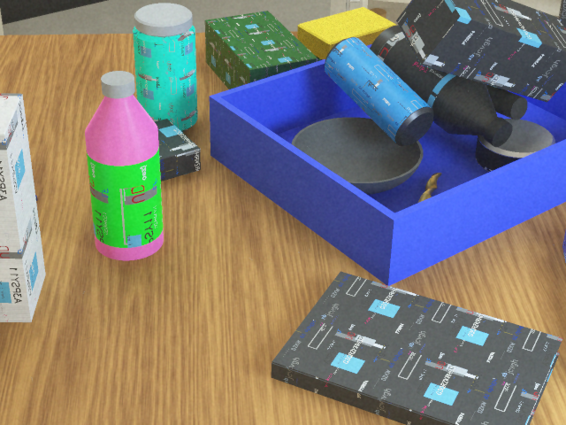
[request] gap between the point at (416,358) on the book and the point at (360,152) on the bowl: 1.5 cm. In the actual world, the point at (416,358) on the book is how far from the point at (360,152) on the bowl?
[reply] About 36 cm, going by the photo. Is 1.5 cm a typo?
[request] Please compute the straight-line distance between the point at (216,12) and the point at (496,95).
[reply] 253 cm
